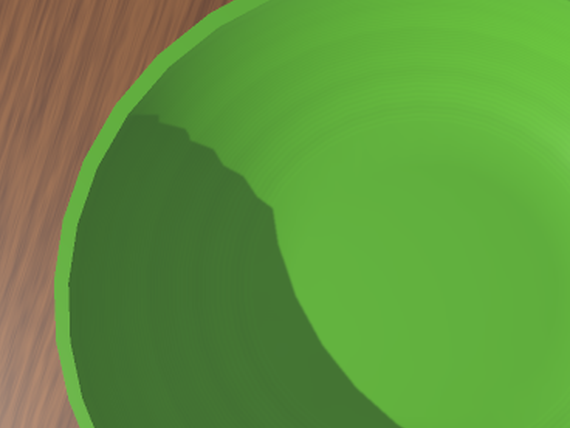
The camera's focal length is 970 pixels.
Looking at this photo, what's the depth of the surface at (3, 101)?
23.5 cm

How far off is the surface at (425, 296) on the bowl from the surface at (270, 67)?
6.4 cm

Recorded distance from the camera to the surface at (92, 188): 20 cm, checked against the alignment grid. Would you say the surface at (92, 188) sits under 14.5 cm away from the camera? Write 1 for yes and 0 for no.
0

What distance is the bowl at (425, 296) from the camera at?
22.2 cm

